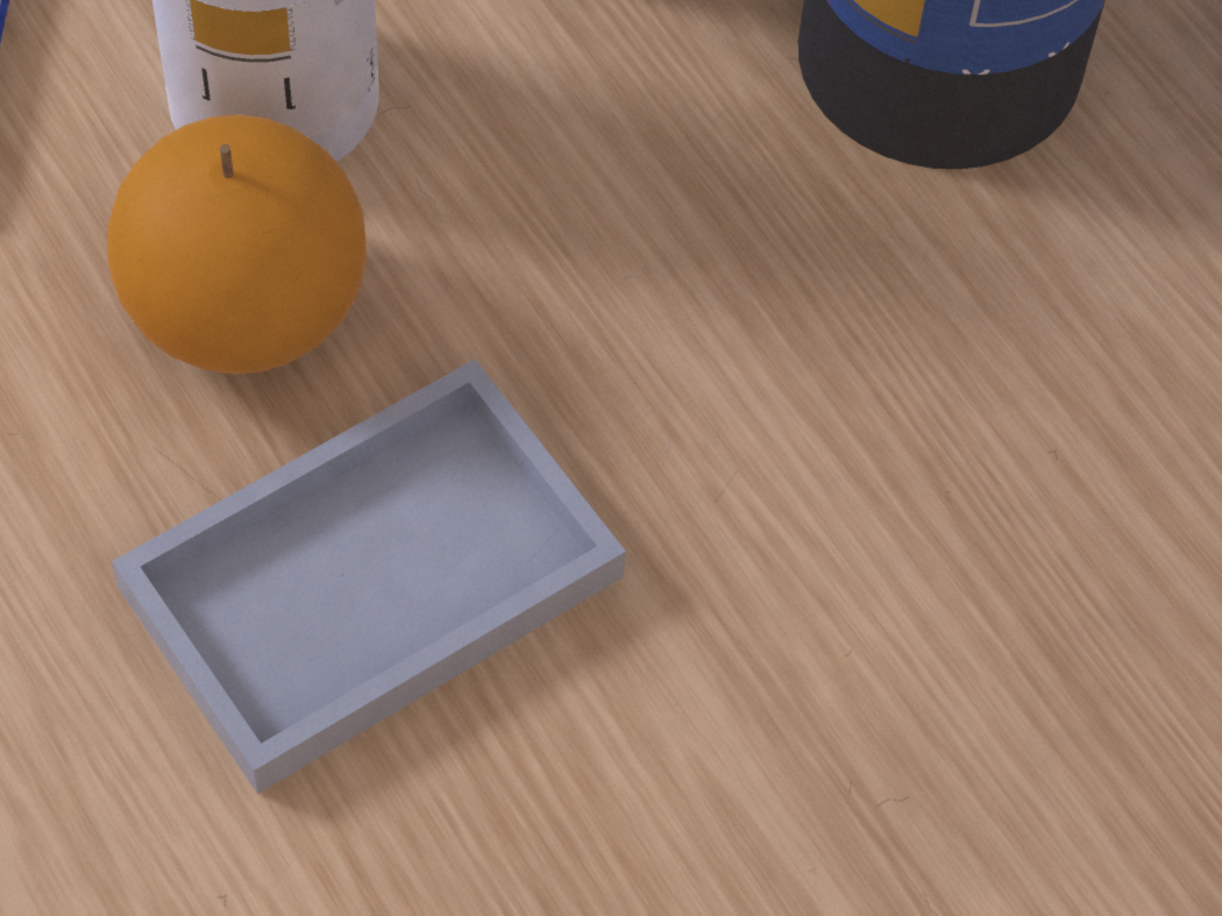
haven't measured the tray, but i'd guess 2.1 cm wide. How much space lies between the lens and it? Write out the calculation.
Real size ≈ 6.7 cm
Endpoints: (303, 454), (440, 684)
Apparent size = √((440 − 303)² + (684 − 454)²) = 268 px
Focal length ≈ 2950 px
Depth = focal length × real size / apparent size = 2950 × 6.7 / 268 = 73.8 cm
